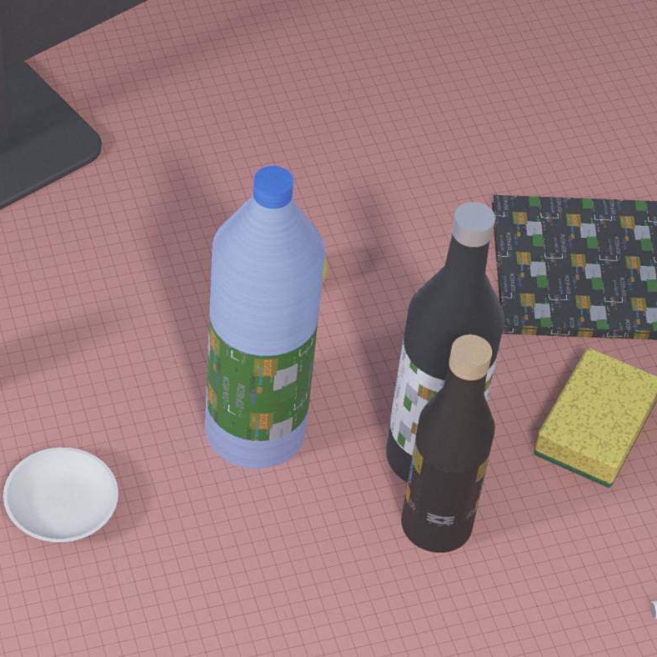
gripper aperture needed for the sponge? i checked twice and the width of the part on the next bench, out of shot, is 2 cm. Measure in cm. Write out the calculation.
Distance from the camera ≈ 171.7 cm
Edge pixels: (559, 396), (637, 437)
Size in pixels = √((637 − 559)² + (437 − 396)²) = 88 px
Focal length ≈ 2010 px
Real size = distance from the camera × size in pixels ÷ focal length = 171.7 × 88 ÷ 2010 = 7.5 cm
